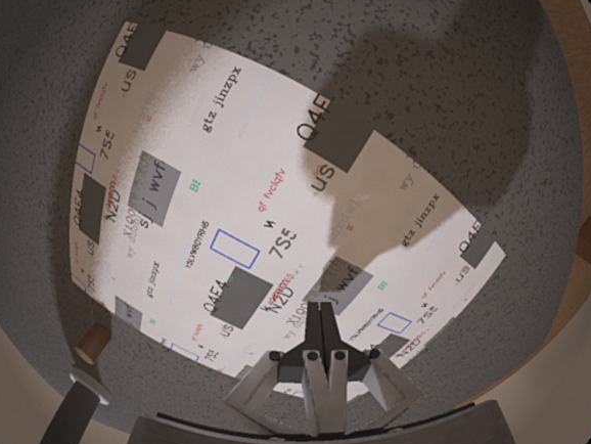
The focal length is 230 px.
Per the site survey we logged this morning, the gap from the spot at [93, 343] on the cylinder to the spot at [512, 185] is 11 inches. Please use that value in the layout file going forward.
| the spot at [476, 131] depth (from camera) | 3 inches |
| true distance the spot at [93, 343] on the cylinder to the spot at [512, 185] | 11 inches |
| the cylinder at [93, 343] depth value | 4 inches |
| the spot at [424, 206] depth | 3 inches |
